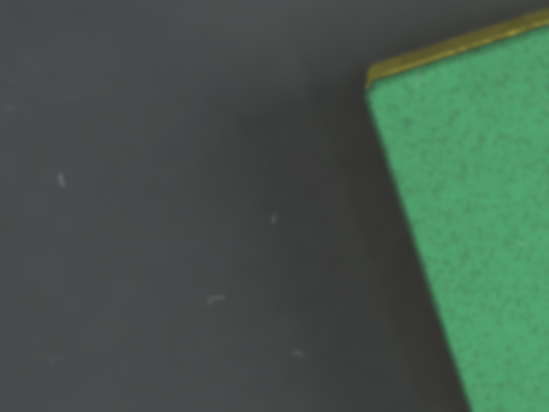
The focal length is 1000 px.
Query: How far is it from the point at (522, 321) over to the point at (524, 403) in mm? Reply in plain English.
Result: Straight-line distance, the point at (522, 321) to the point at (524, 403): 19 mm.
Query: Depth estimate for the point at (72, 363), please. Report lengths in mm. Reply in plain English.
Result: The depth at the point at (72, 363) is 250 mm.
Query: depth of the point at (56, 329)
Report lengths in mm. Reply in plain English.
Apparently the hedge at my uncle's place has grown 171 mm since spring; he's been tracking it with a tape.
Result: Along the camera's viewing axis, the point at (56, 329) is 248 mm out.
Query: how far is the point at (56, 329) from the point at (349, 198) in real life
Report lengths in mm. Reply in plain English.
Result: Taking depth into account, the point at (349, 198) and the point at (56, 329) are 78 mm apart.
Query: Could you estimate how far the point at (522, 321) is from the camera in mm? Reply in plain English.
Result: Measured from the camera, the point at (522, 321) is 206 mm away.
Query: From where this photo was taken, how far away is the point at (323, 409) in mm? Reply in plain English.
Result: The point at (323, 409) is at a depth of 247 mm.
